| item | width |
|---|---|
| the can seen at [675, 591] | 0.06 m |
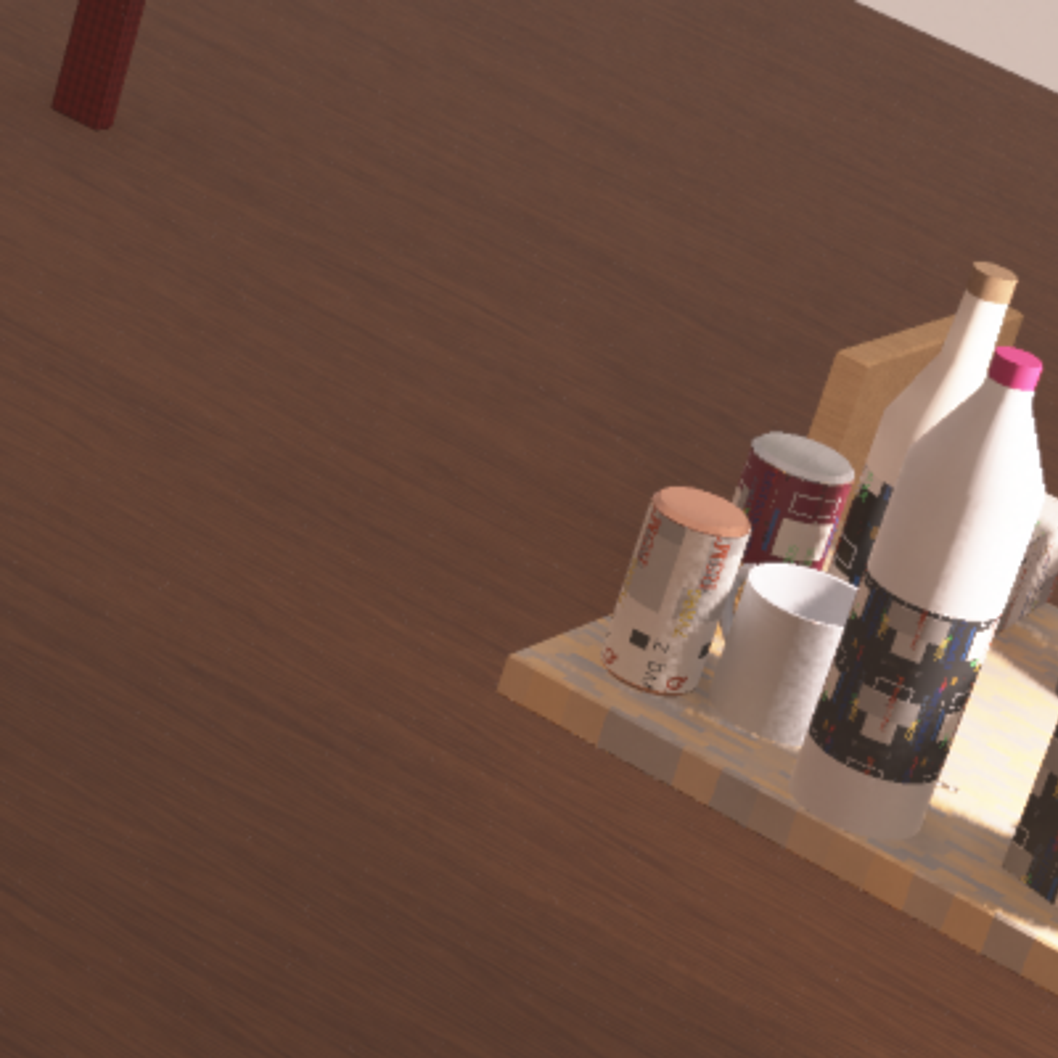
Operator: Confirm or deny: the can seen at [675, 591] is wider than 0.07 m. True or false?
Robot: false
